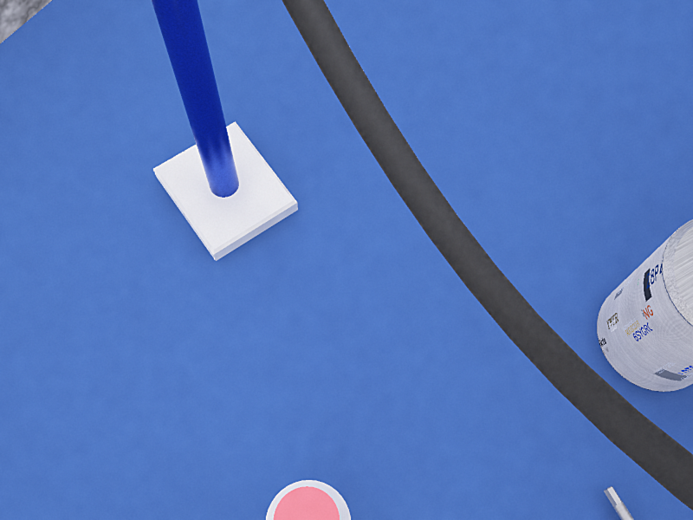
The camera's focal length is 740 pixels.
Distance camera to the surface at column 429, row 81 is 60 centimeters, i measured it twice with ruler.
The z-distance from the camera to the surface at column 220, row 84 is 59.4 centimeters.
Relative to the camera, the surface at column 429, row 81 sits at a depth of 60 centimeters.
